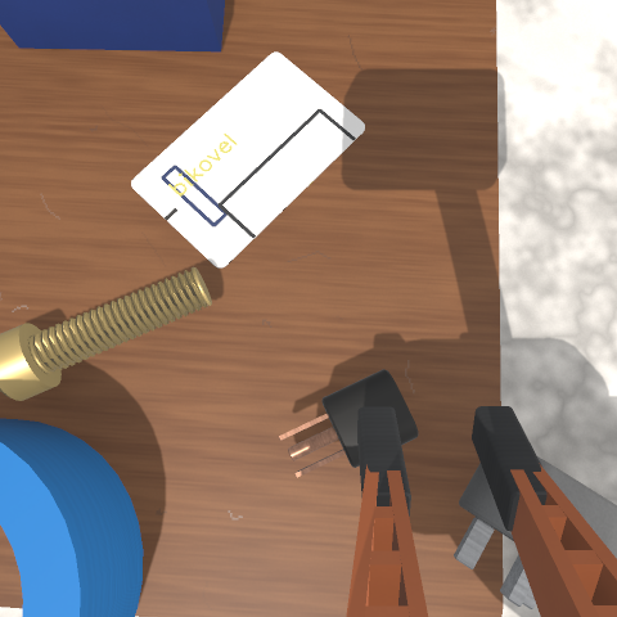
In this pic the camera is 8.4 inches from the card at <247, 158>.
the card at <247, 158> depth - 8.4 inches
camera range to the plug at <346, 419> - 6.3 inches
